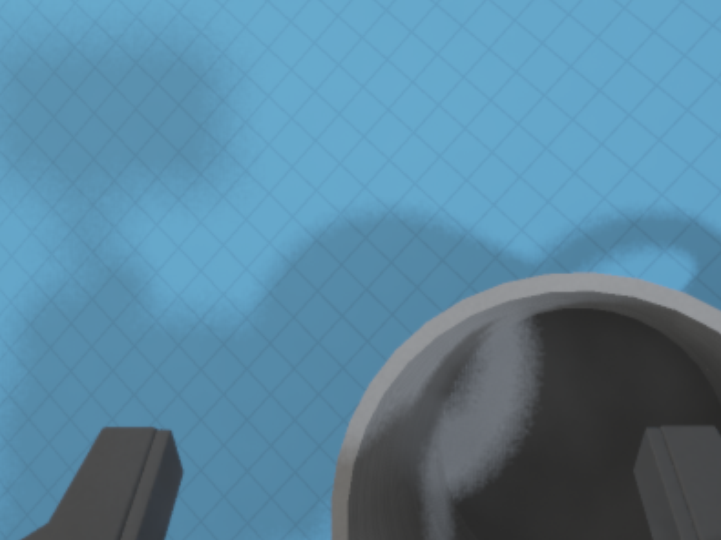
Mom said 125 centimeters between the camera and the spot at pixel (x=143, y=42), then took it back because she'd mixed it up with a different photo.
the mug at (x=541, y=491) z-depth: 21 centimeters.
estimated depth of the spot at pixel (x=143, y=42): 26 centimeters.
